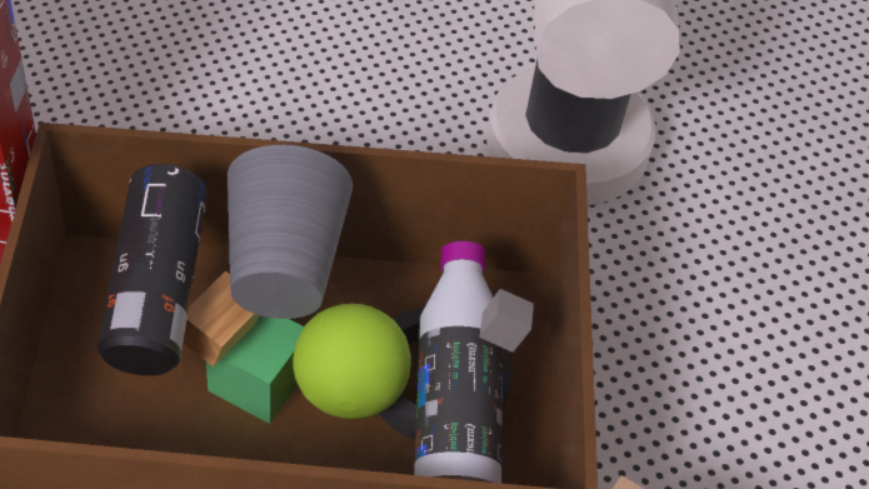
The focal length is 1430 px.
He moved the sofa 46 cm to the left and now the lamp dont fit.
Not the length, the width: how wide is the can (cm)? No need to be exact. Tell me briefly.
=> Width-wise, the can comes in at 5 cm.
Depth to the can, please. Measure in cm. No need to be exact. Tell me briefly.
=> The camera is separated from the can by 91 cm.
